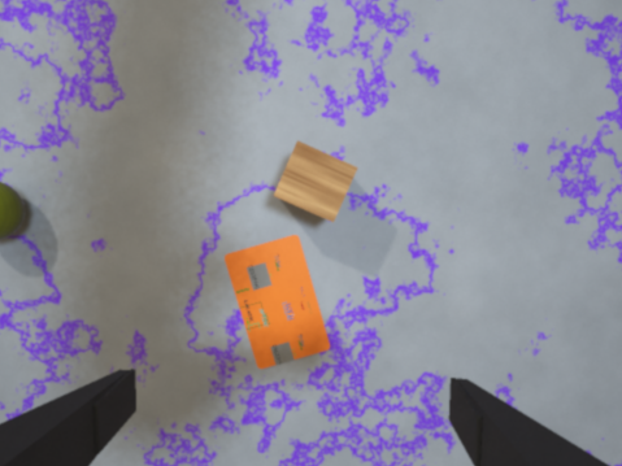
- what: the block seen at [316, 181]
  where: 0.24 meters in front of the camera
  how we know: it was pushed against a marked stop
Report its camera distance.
0.24 meters
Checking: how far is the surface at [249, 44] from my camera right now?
0.274 meters
